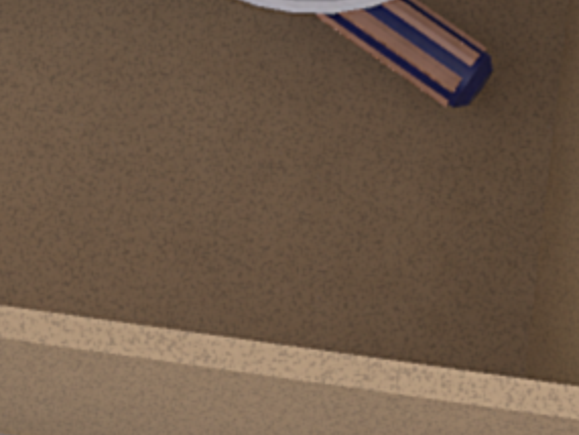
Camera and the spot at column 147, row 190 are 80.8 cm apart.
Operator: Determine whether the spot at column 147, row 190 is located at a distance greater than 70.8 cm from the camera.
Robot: Yes.
